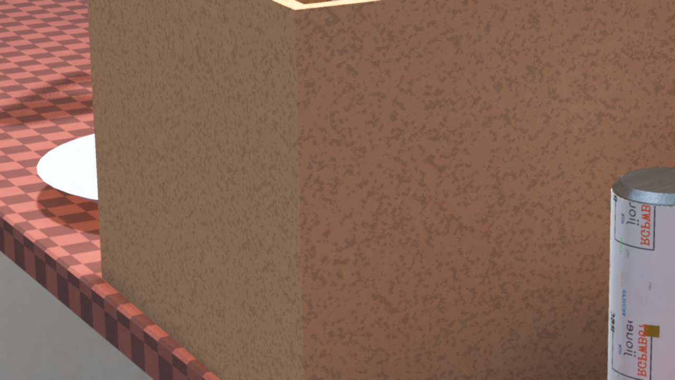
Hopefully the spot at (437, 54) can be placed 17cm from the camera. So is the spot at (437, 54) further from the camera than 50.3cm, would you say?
yes
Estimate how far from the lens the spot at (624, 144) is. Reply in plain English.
The camera sees the spot at (624, 144) at a depth of 106.2cm.
